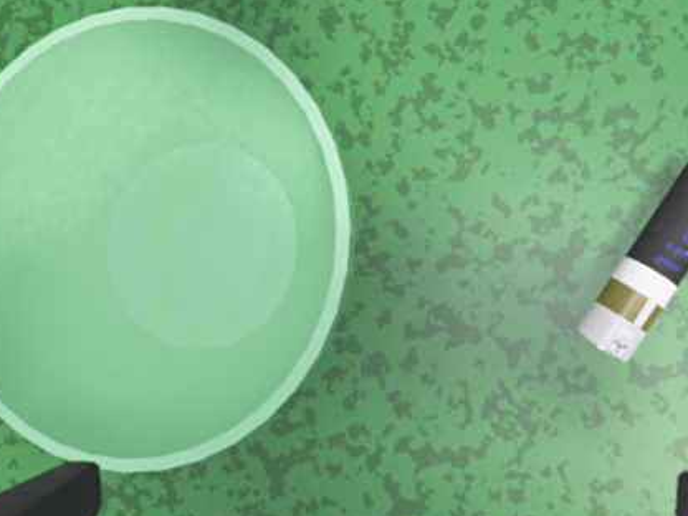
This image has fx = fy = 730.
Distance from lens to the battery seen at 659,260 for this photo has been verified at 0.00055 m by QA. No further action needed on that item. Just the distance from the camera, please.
It looks closer to 0.169 m, so I'd double-check that 0.00055 m.
